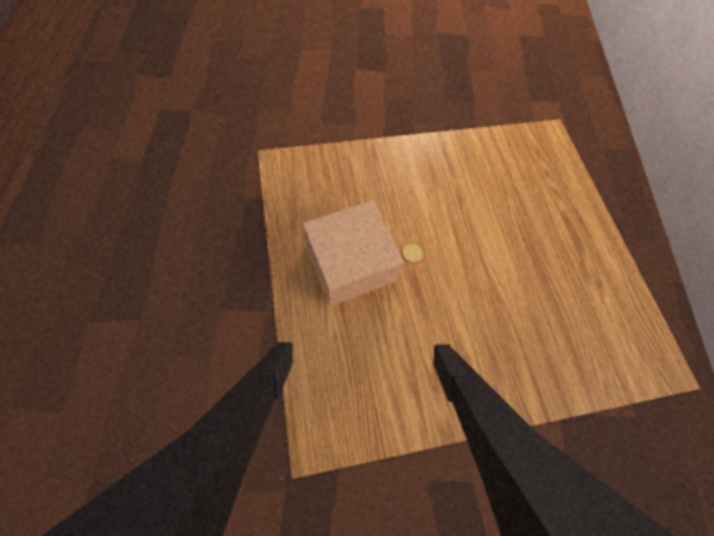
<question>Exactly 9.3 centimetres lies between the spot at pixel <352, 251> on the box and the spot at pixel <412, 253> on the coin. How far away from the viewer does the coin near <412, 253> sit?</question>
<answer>41.9 centimetres.</answer>
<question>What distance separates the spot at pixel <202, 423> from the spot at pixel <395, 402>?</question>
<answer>28.7 centimetres.</answer>
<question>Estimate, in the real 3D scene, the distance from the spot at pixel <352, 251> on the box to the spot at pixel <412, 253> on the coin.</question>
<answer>9.3 centimetres.</answer>
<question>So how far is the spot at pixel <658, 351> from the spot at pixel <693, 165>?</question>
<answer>42.4 centimetres.</answer>
